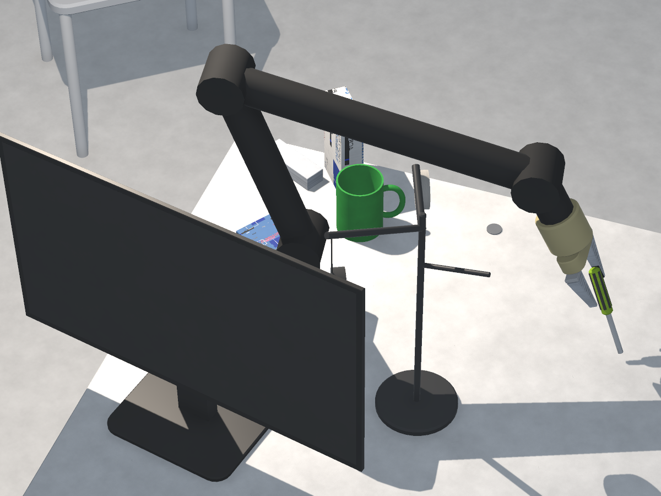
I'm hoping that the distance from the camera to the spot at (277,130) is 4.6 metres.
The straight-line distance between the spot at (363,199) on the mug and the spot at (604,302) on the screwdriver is 0.4 metres.
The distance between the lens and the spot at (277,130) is 5 metres.
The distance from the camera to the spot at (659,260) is 3.4 metres.
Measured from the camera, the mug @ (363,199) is 3.3 metres away.
